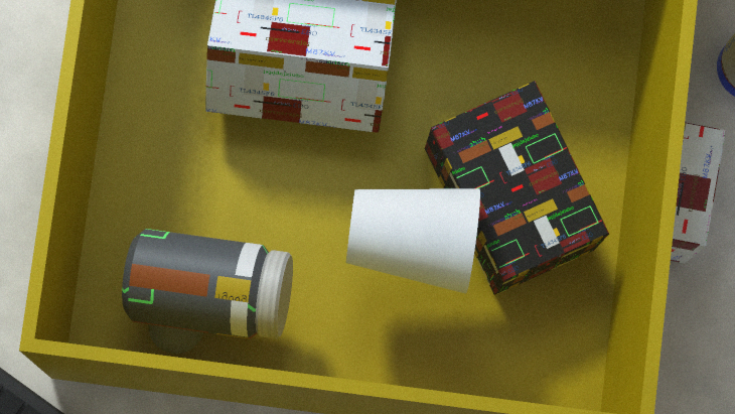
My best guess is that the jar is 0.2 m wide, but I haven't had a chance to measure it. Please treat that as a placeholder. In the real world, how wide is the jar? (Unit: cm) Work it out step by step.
Depth ≈ 131.7 cm
Edge pixels: (200, 330), (213, 238)
Apparent span = √((213 - 200)² + (330 - 238)²) = 93 px
Focal length ≈ 1950 px
True span = depth × apparent span / focal length = 131.7 × 93 / 1950 = 6.3 cm
